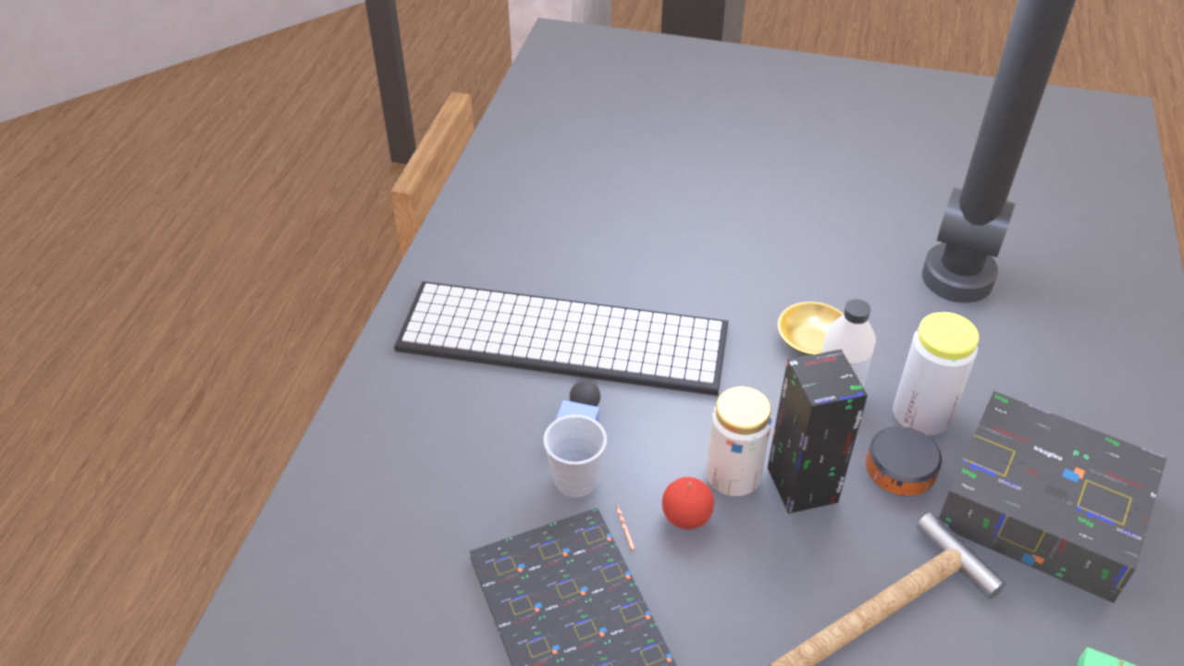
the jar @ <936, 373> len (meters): 0.15
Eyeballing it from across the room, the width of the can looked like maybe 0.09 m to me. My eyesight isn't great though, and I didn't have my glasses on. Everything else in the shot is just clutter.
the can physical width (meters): 0.08
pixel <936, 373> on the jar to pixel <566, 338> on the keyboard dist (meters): 0.47
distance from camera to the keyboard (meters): 1.46
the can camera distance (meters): 1.3
